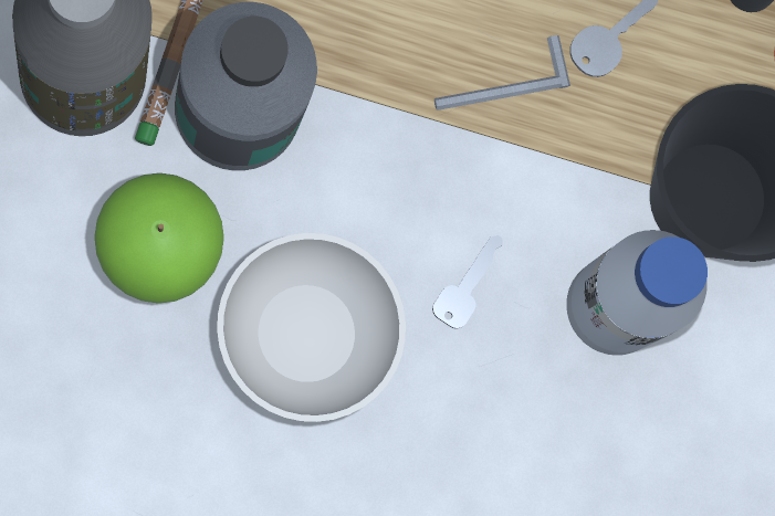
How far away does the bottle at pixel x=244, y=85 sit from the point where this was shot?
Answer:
Approximately 4.1 feet
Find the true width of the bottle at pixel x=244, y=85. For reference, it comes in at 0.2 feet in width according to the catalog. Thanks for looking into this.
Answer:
0.2 feet
